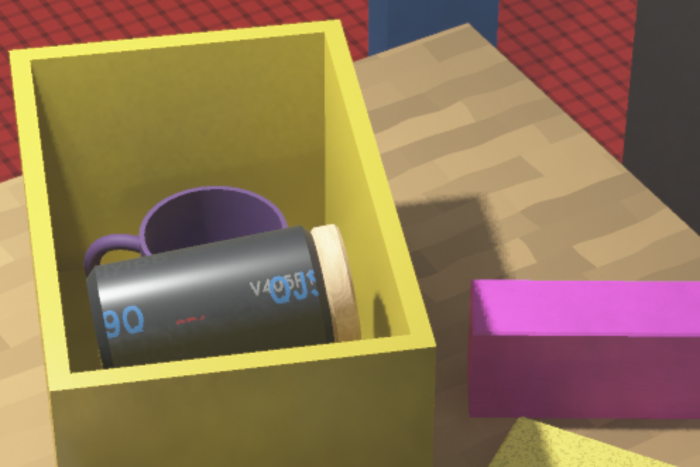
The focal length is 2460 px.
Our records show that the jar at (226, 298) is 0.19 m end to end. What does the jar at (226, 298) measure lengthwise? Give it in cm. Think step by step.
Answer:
Real size ≈ 19.0 cm (given)
Answer: 19.0 cm
